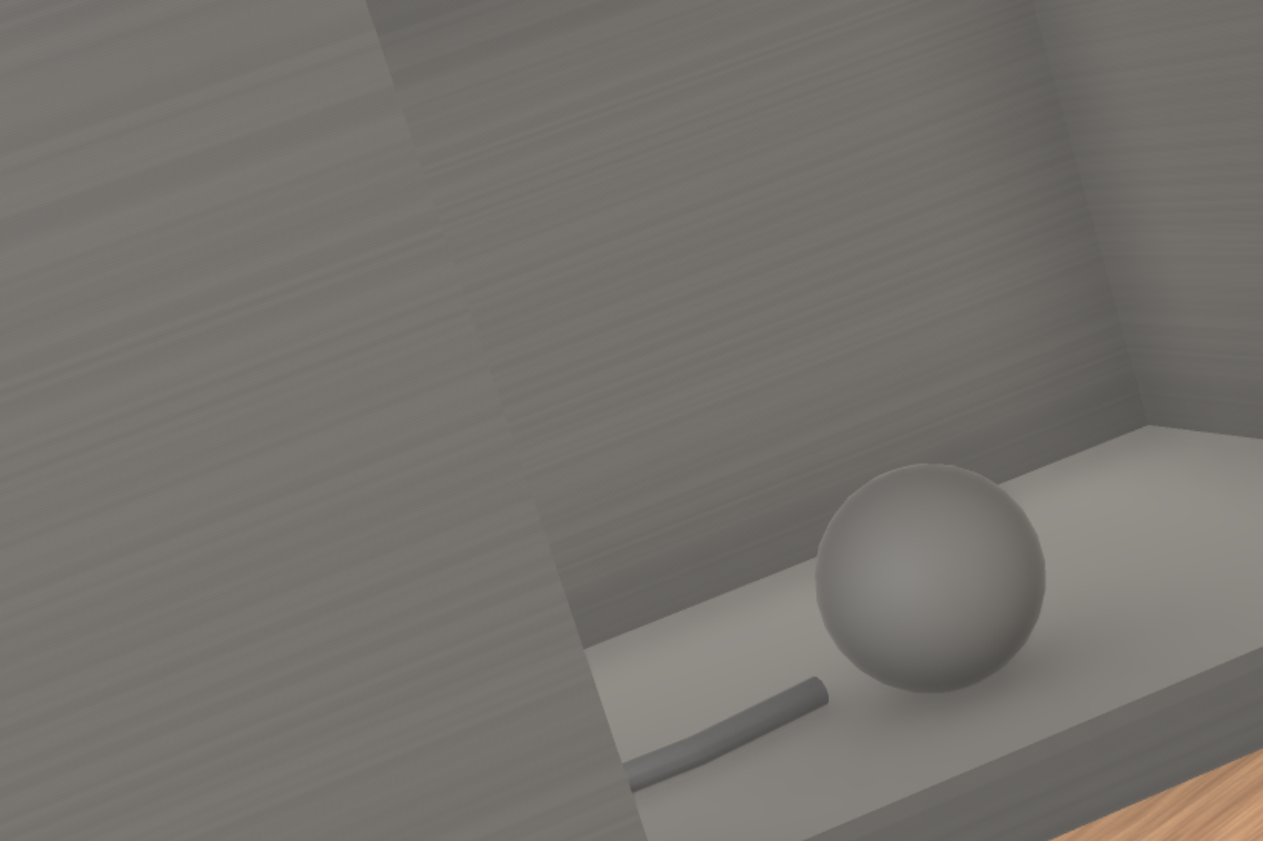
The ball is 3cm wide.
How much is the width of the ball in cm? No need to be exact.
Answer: 3cm
